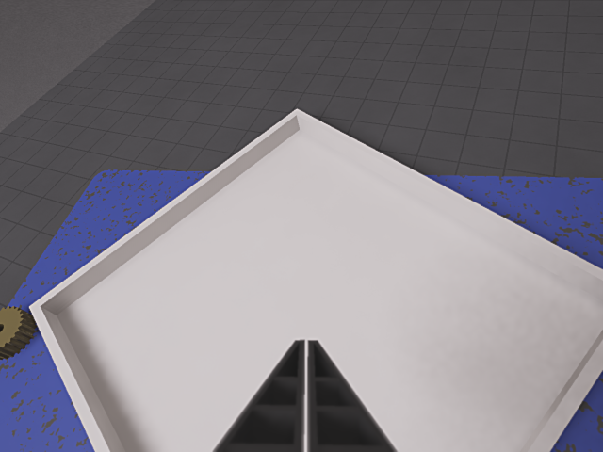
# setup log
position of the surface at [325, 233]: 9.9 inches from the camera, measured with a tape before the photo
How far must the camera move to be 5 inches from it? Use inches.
4.9 inches
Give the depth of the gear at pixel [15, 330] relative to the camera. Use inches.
9.4 inches
